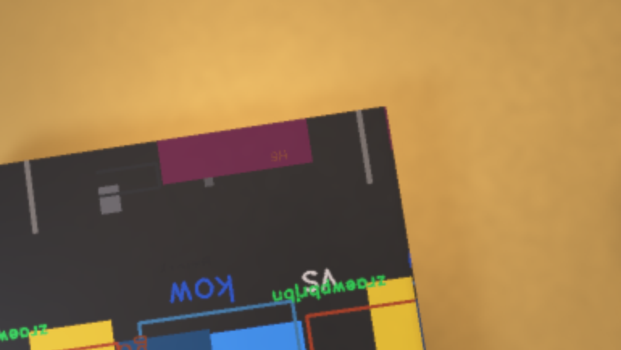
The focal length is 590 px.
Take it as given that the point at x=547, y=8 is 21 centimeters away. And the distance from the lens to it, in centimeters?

21 centimeters

